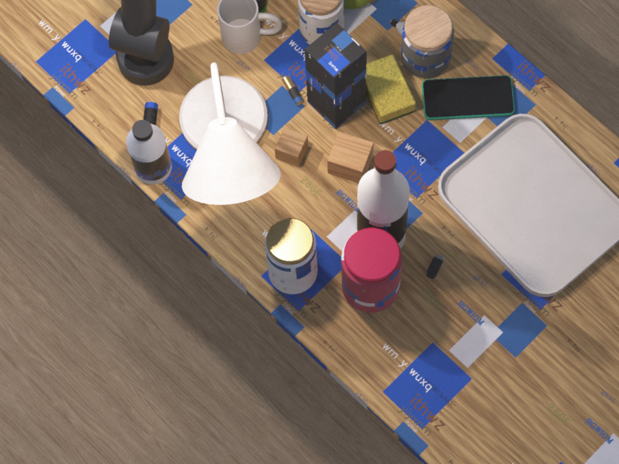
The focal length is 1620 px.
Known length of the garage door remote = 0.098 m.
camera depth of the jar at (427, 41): 2.5 m
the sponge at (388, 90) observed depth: 2.6 m
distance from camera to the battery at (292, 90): 2.6 m
